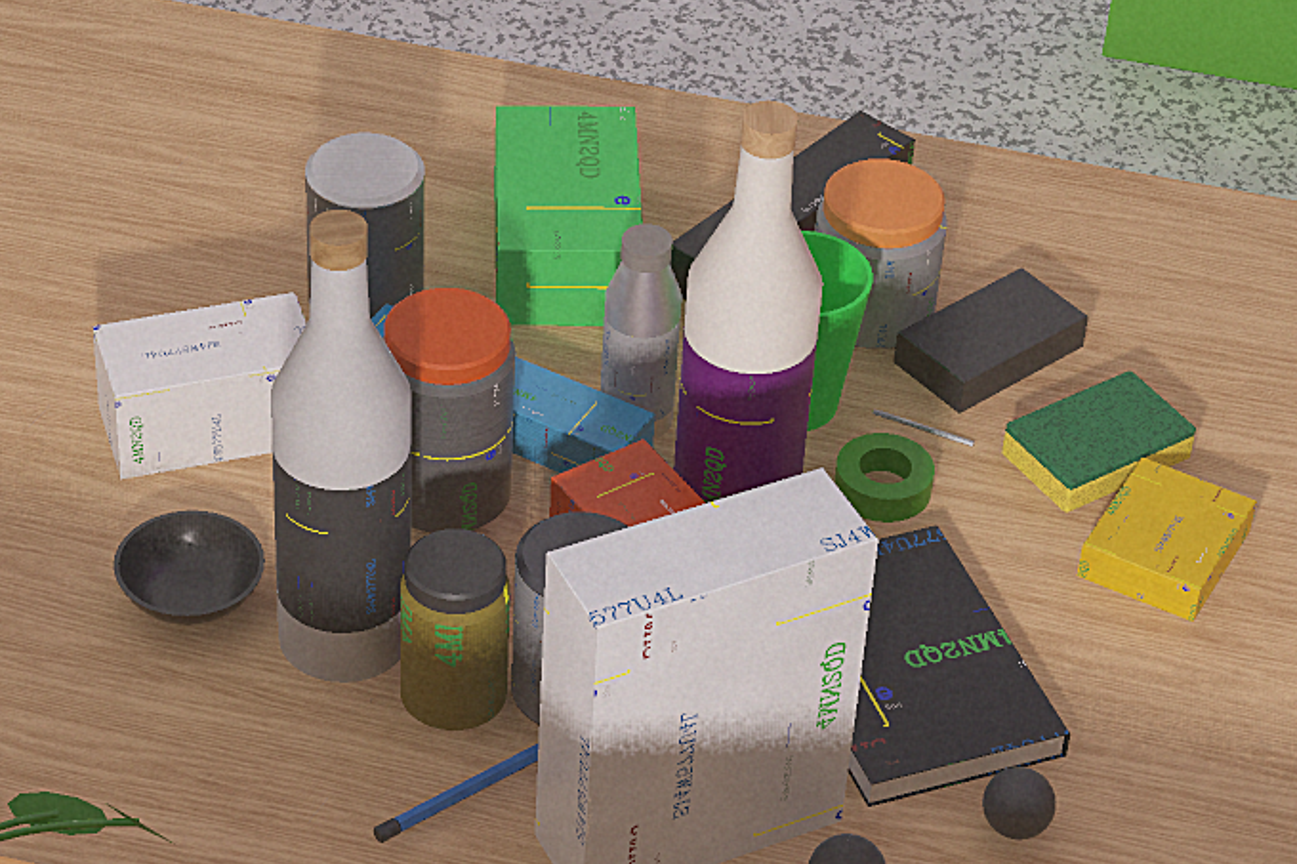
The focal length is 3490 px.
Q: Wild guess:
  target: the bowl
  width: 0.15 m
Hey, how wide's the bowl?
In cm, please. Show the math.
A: Depth ≈ 203.1 cm
Edges: (115, 568), (262, 568)
Size in the image = 262 − 115 = 147 px
Actual size = depth × size in the image / focal length = 203.1 × 147 / 3490 = 8.6 cm
